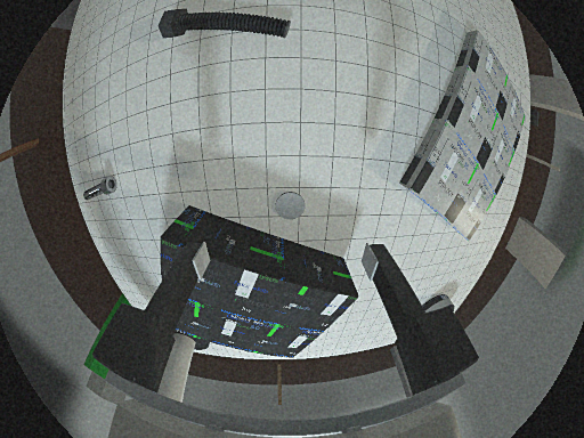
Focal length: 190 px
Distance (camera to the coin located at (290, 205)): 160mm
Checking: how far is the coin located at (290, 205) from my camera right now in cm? 16 cm
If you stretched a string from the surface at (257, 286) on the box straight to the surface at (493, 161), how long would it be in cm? 27.8 cm
